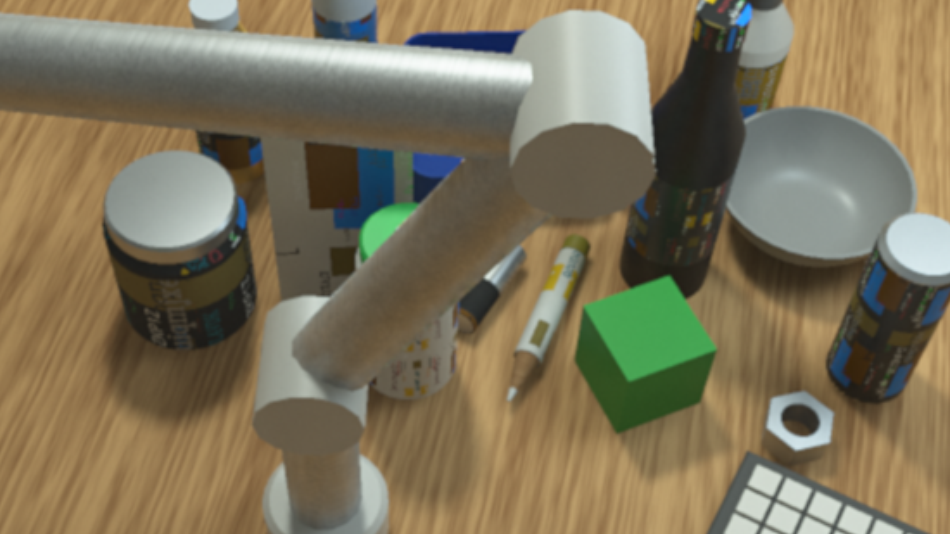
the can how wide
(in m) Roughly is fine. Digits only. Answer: 0.05
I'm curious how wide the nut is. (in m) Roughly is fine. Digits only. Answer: 0.04
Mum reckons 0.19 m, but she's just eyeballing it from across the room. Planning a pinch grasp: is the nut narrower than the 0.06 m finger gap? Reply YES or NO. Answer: YES
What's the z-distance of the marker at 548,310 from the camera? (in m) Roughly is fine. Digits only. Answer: 0.91
